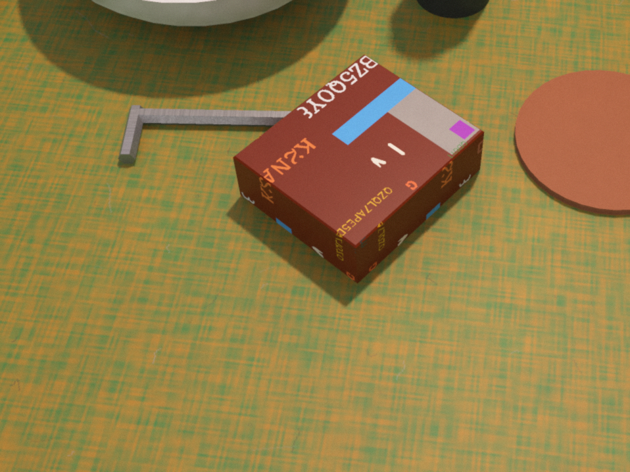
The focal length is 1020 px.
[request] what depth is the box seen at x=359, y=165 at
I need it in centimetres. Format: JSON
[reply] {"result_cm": 45.1}
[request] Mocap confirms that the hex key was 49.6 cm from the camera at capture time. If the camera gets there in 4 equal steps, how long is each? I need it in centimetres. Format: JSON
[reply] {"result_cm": 12.4}
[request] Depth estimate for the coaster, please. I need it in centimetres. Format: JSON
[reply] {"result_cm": 49.5}
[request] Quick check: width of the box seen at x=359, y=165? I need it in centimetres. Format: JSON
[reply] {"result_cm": 9.1}
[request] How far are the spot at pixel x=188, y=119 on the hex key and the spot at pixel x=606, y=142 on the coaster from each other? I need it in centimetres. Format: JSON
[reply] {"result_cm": 20.4}
